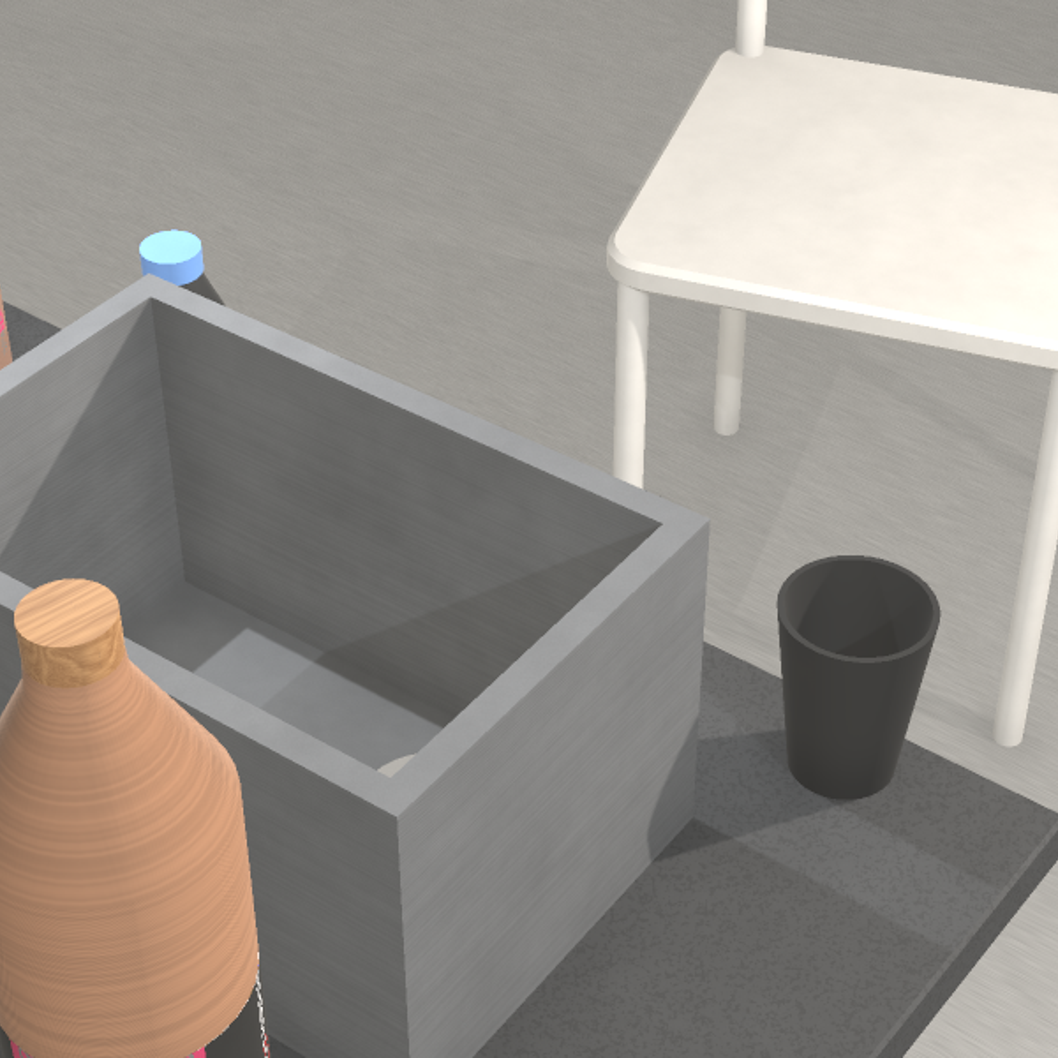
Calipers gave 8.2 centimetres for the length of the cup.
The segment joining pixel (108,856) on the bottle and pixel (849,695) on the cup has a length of 30.7 centimetres.
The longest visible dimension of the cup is 8.2 centimetres.
